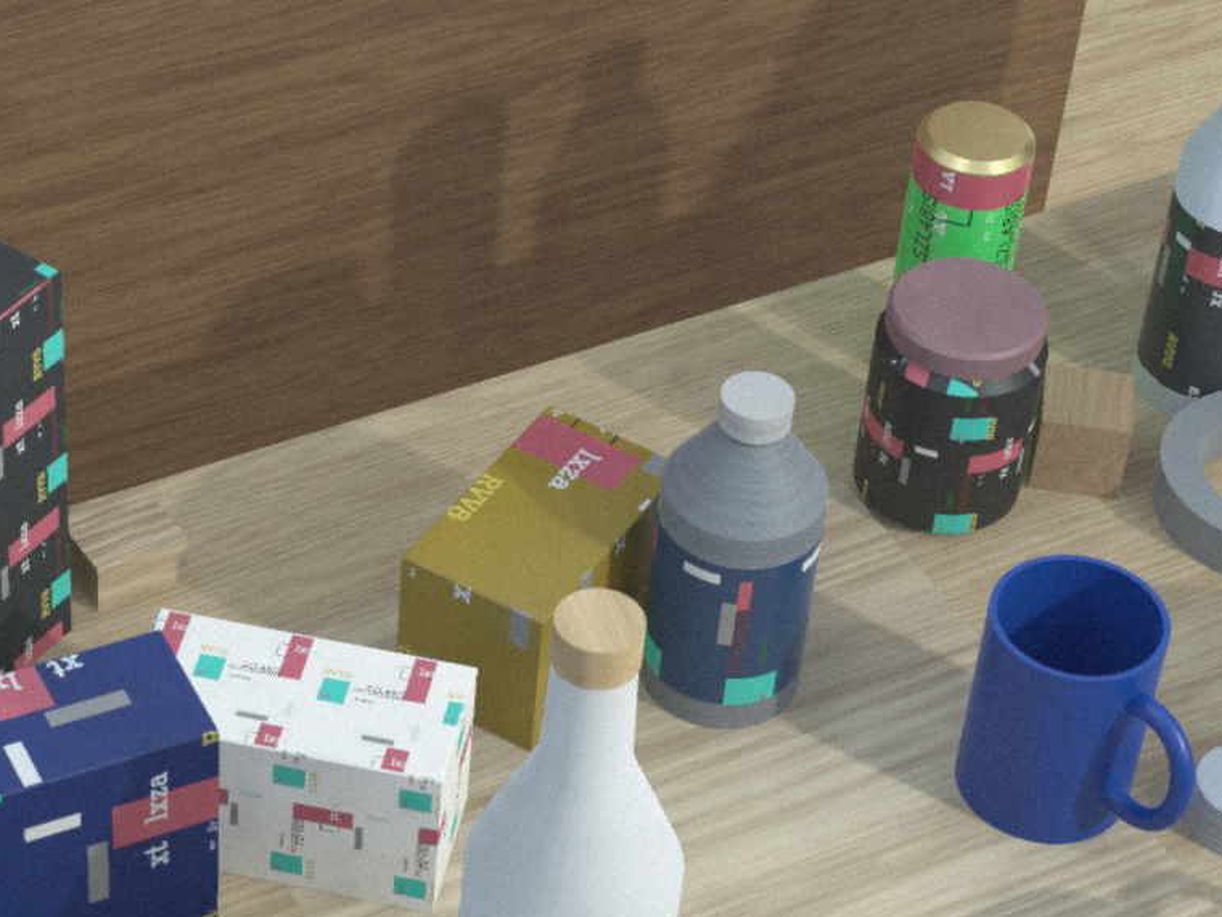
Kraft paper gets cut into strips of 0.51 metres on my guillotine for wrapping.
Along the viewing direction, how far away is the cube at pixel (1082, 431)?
1.69 metres
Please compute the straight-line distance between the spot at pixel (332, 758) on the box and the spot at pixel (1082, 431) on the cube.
0.42 metres
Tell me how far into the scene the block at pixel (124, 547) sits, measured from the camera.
1.64 metres
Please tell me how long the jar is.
0.12 metres
